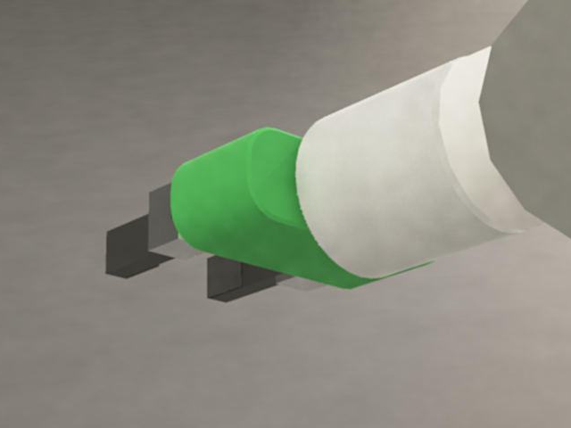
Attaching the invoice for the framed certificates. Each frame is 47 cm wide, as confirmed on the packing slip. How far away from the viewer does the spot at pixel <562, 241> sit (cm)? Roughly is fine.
142
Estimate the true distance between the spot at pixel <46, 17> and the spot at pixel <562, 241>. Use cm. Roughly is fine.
149
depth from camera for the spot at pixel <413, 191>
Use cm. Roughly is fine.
55
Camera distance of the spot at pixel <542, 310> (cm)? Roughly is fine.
126
